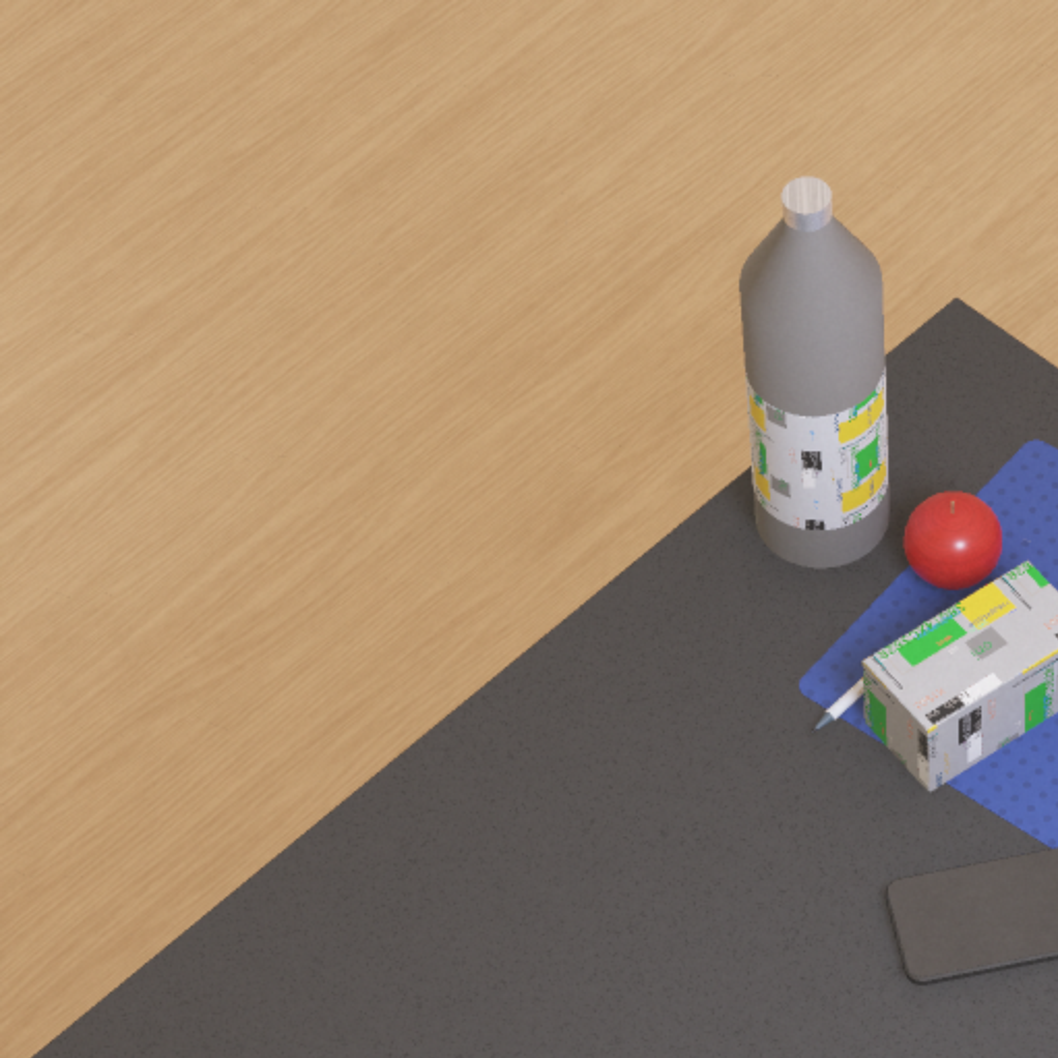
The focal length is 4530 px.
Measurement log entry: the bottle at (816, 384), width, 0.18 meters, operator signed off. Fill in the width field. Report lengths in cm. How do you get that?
Physical size ≈ 18.0 cm (from the question)
So the width is 18.0 cm.
